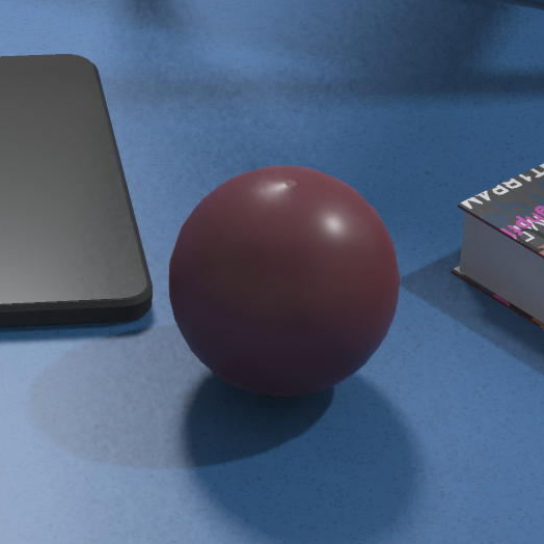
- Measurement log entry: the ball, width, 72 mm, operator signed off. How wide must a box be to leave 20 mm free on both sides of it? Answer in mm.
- 112 mm
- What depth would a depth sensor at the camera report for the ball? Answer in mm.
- 1084 mm
